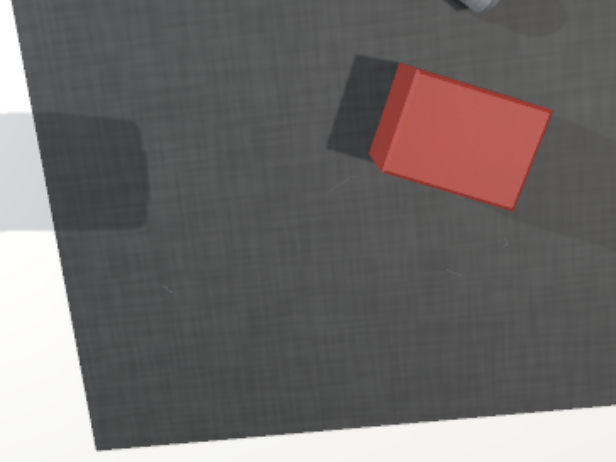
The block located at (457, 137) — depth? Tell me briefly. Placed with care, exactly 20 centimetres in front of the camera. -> That's 20 centimetres.
